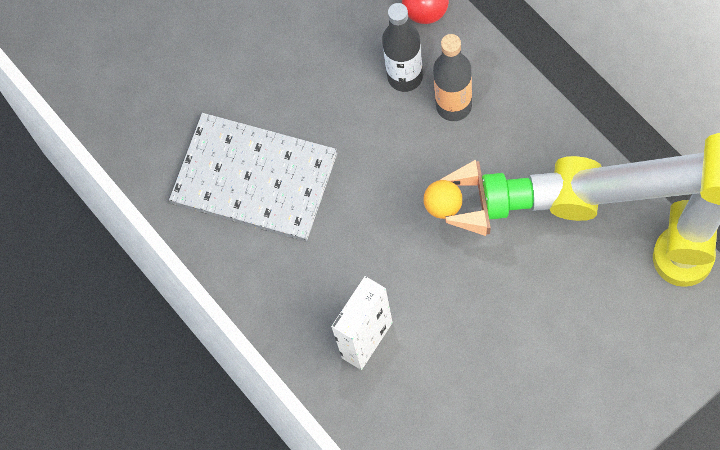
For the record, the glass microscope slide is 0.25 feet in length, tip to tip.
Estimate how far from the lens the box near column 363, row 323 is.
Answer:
I'd estimate 7.6 feet.
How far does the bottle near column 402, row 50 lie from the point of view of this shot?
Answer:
Approximately 8.2 feet.
